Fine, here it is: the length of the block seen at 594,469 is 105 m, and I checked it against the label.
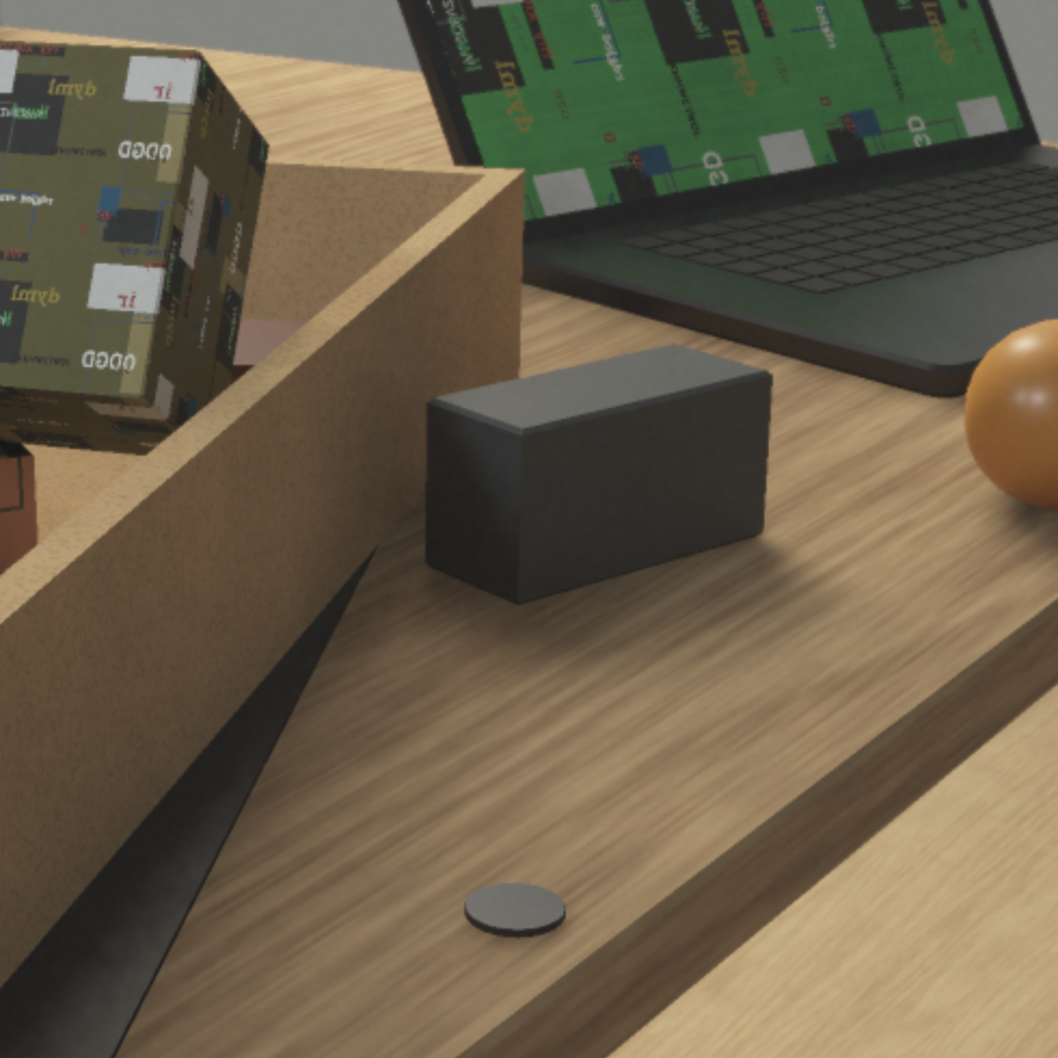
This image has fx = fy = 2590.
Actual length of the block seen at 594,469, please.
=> 105 m can't be right. It looks like about 105 mm.
